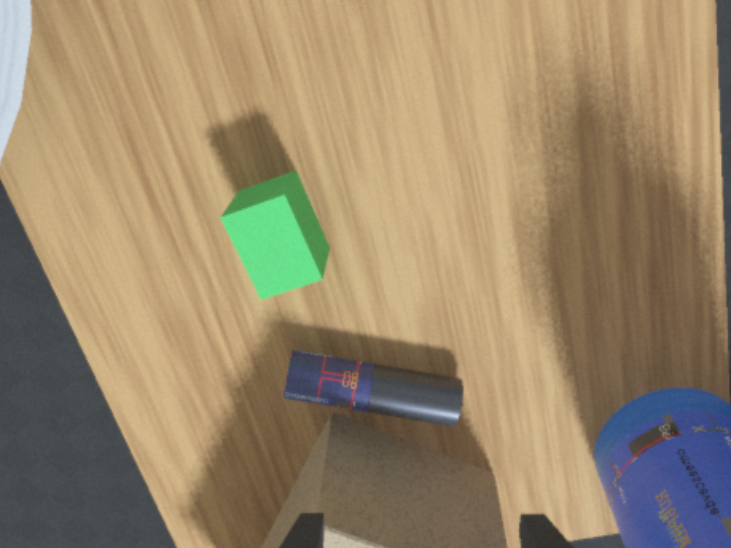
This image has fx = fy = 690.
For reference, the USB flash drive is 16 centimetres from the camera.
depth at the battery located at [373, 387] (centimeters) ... 25.2
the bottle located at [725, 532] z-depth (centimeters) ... 20.2
